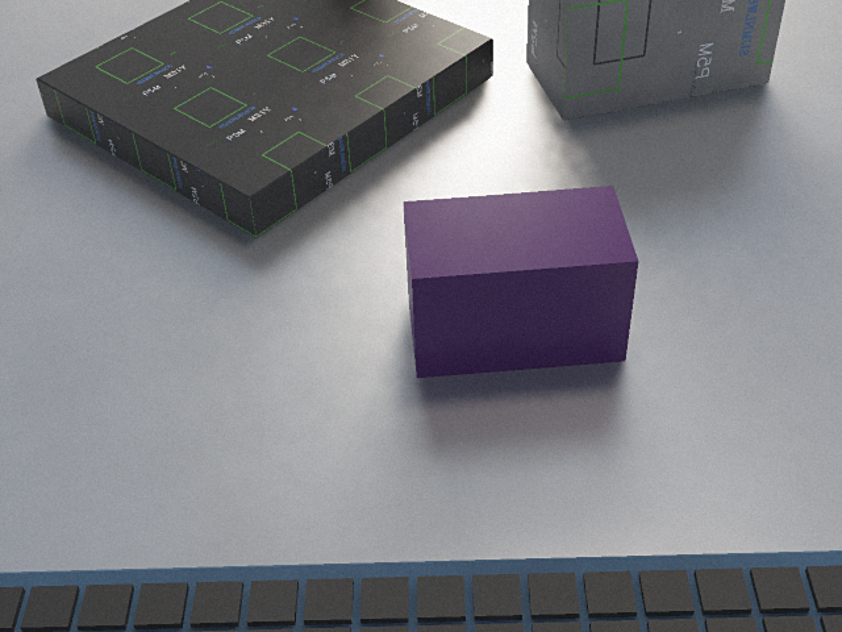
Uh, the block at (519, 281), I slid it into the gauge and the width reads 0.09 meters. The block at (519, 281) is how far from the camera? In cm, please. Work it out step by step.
True size = 9.0 cm (given)
Edge pixels: (409, 289), (636, 272)
Size in the image = sqrt((636 - 409)^2 + (289 - 272)^2) = 228 px
Focal length ≈ 1130 px
Distance from the camera = focal length * true size / size in the image = 1130 * 9.0 / 228 = 44.6 cm
